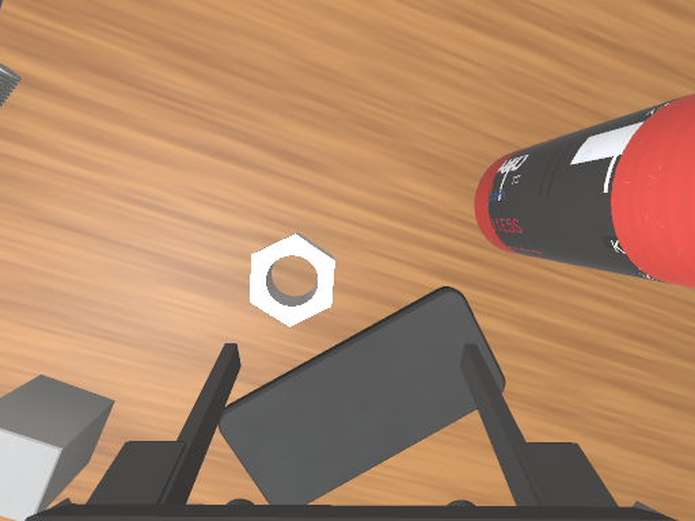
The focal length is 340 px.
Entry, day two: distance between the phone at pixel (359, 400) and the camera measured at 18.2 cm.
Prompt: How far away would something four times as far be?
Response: 72.8 cm

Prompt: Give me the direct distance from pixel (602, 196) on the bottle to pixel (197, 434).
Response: 12.9 cm

